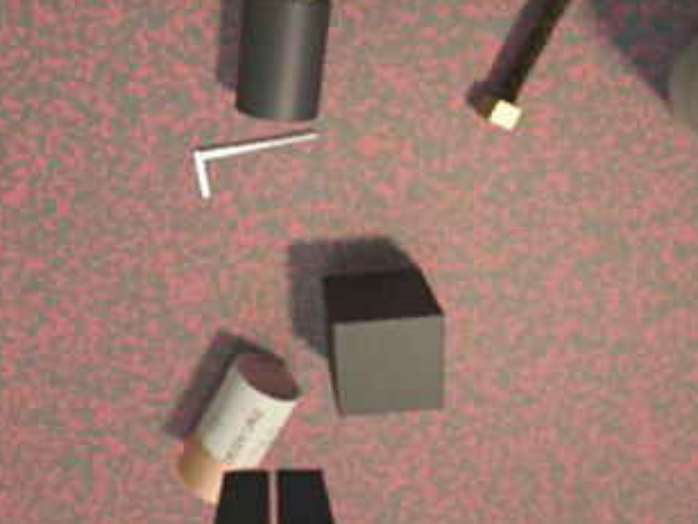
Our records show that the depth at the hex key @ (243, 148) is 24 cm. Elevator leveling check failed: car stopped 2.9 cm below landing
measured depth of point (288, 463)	29 cm.
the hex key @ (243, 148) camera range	24 cm.
